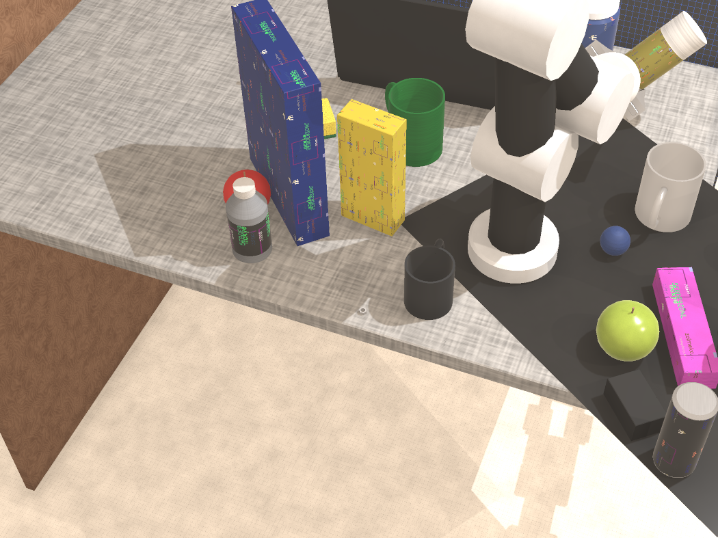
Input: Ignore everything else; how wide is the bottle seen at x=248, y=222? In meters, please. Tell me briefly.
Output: Somewhere near 0.06 meters.
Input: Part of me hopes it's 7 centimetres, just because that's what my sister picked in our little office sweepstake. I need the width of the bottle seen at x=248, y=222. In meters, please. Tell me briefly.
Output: Roughly 0.06 meters.
